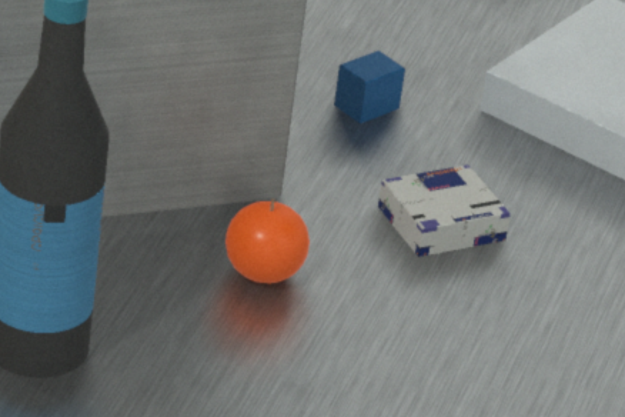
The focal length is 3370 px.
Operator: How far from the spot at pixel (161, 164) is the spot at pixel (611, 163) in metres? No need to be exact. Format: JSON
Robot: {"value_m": 0.4}
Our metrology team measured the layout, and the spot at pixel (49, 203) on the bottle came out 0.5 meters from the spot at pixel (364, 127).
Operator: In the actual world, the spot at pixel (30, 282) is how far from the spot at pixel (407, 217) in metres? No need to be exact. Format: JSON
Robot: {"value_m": 0.4}
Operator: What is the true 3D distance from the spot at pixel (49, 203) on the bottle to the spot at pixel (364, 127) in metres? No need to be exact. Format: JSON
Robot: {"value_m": 0.5}
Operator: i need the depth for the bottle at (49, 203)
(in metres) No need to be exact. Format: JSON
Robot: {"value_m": 2.5}
